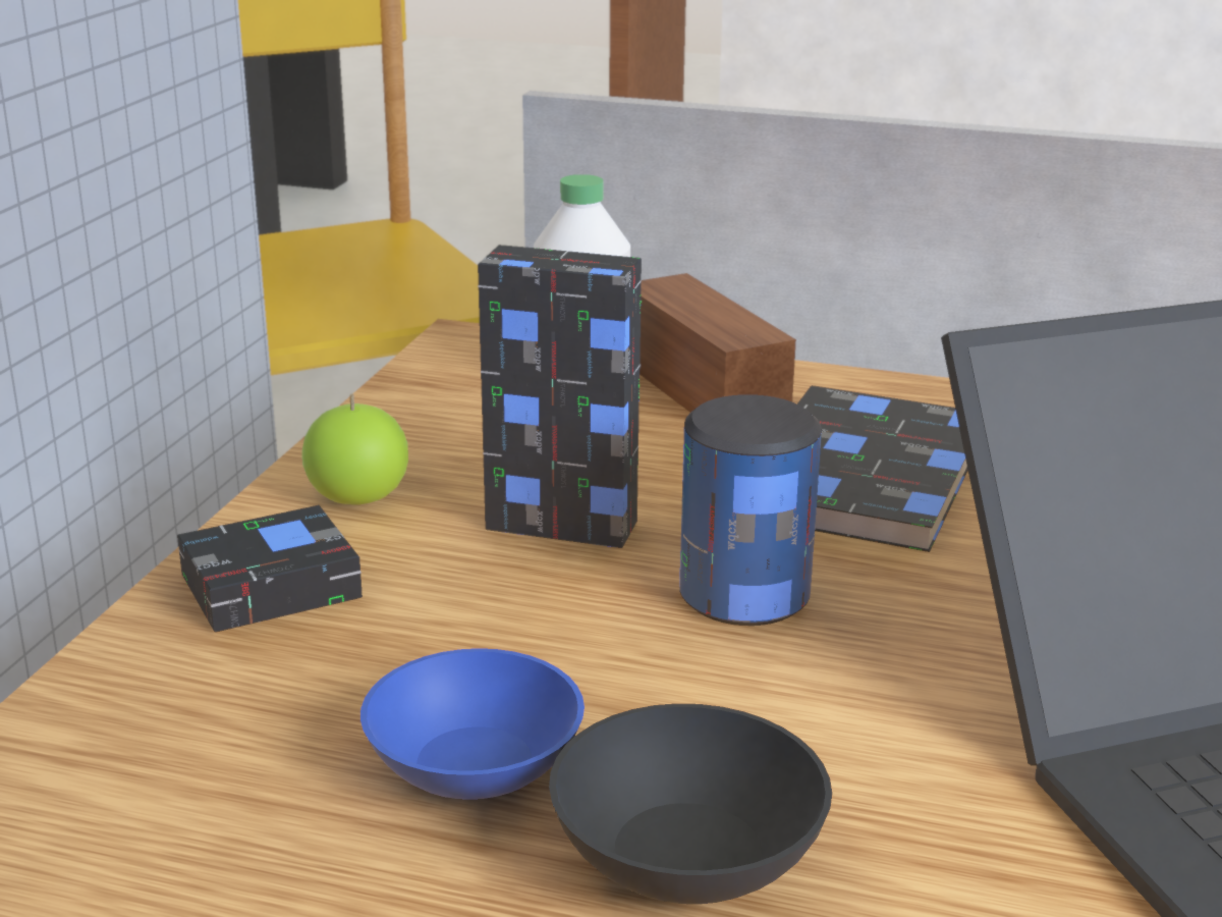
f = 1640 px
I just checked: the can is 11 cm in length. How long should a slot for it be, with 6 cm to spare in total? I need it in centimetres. That comes to 17 cm.
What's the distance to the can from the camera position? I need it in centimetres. The distance from the camera to the can is 76 cm.
